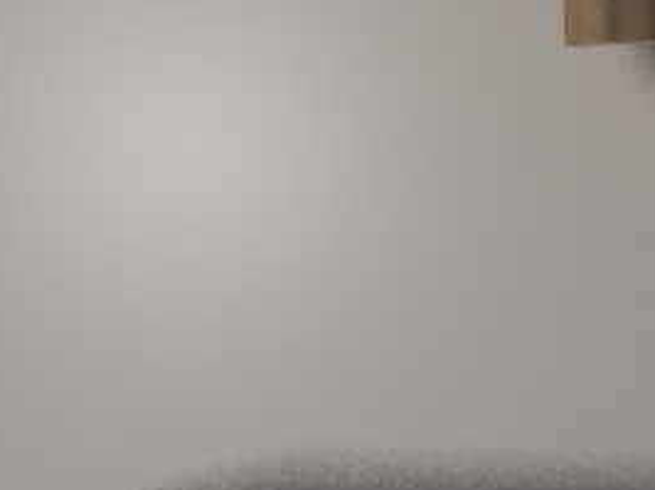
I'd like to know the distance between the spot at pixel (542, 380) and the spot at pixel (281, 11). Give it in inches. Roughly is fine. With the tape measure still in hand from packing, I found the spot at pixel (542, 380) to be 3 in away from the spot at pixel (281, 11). 3 in
